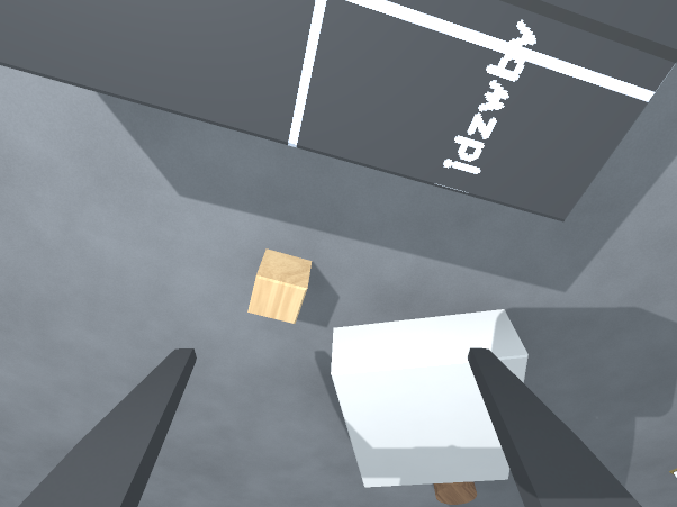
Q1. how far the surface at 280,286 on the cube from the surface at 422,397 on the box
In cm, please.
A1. 9.5

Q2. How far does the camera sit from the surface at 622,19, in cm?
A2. 5.3

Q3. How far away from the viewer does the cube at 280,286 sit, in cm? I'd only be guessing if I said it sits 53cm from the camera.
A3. 15.7

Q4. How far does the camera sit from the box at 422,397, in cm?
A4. 18.3

